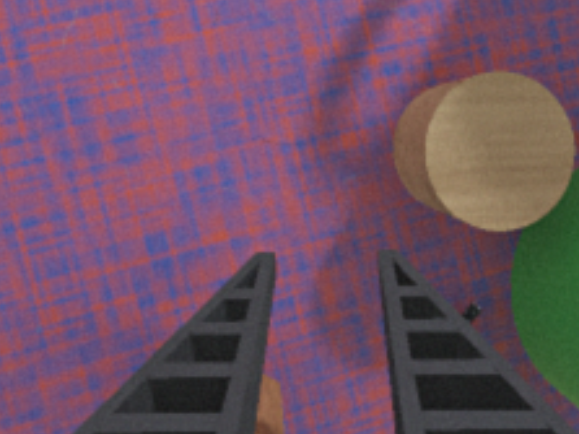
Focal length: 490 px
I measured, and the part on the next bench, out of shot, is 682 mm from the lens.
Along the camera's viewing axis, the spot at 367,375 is 196 mm out.
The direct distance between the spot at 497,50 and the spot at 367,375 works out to 134 mm.
